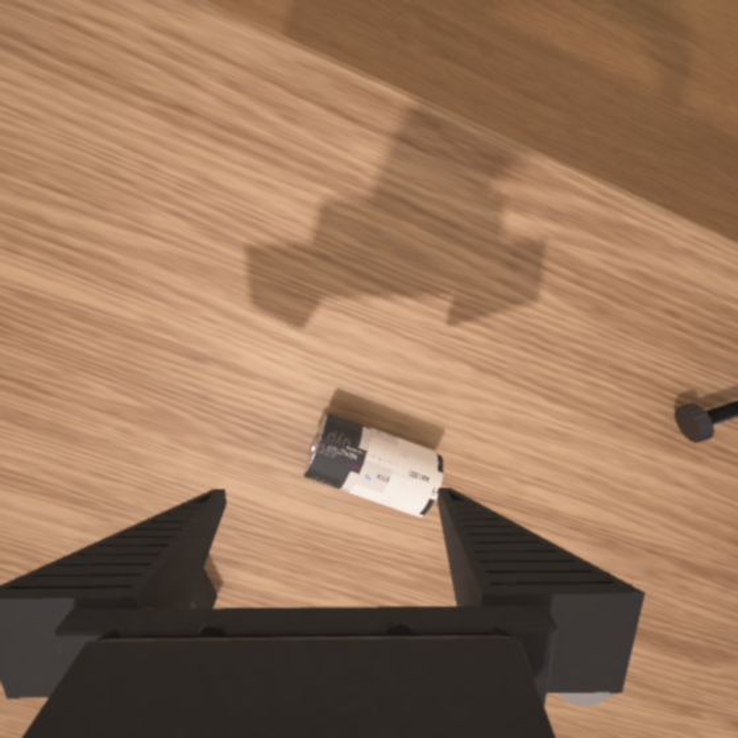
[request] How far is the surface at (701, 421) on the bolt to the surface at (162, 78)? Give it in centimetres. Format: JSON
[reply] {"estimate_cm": 28.7}
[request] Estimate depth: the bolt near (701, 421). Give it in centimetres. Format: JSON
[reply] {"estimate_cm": 21.6}
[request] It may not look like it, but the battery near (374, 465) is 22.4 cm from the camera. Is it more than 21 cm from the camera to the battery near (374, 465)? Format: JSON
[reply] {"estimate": true}
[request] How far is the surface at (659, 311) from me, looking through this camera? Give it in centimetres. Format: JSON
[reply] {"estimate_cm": 23.8}
